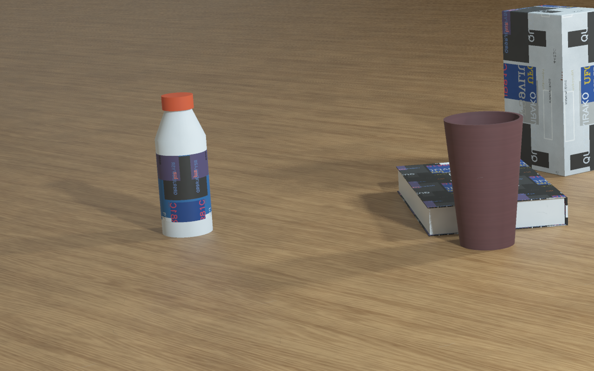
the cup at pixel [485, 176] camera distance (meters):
1.23
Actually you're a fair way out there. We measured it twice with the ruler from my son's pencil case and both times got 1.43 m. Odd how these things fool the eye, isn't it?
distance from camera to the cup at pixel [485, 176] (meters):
1.43
